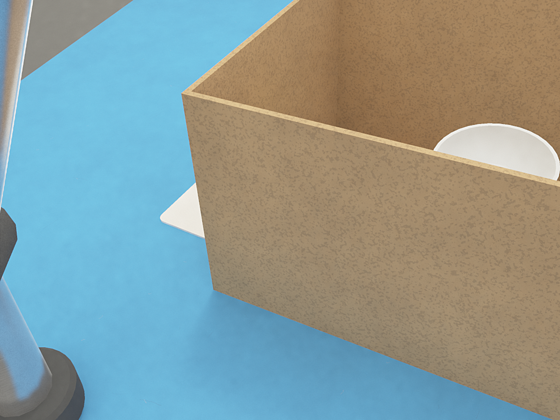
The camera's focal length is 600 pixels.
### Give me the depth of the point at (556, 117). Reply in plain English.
It's about 629 mm away.

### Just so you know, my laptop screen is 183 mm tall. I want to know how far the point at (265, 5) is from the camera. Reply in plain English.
Depth: 1117 mm.

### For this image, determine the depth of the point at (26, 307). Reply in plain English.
Maybe 580 mm.

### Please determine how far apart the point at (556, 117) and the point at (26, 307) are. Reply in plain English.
approx 574 mm

